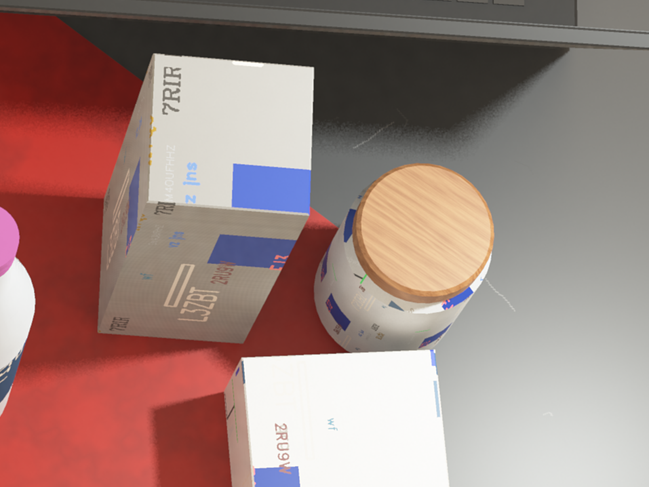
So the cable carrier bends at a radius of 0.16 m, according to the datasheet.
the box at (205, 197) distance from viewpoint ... 1.54 m
